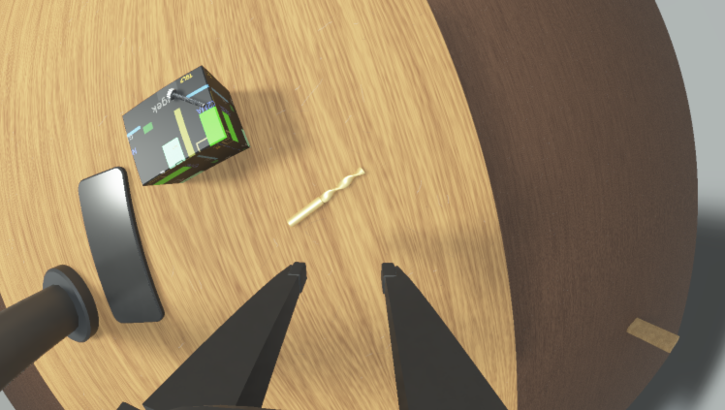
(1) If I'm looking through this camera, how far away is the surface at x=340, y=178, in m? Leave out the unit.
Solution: 0.223
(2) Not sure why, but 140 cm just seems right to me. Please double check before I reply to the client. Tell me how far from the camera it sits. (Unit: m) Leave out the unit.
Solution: 0.223
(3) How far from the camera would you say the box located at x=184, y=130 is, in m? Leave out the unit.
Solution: 0.142
